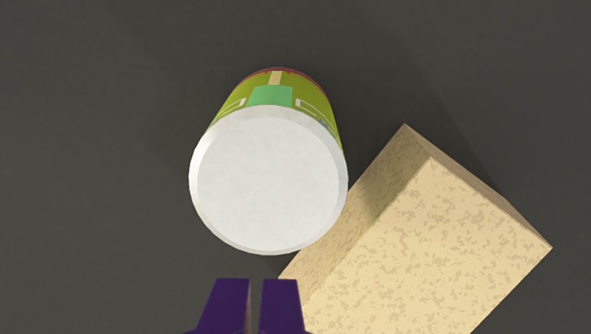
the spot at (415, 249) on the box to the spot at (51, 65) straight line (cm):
23.7
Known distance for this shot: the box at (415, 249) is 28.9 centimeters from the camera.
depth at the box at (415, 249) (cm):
28.9
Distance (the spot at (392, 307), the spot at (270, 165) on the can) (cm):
12.3
